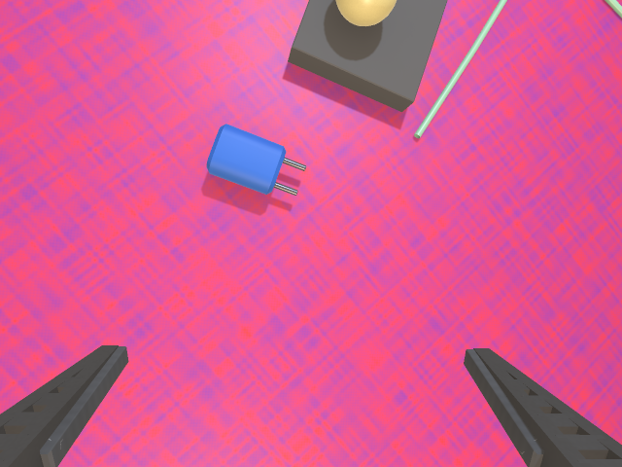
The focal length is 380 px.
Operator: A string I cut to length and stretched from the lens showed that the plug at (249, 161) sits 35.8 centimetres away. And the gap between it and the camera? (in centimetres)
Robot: The camera sees the plug at (249, 161) at a depth of 35.8 centimetres.
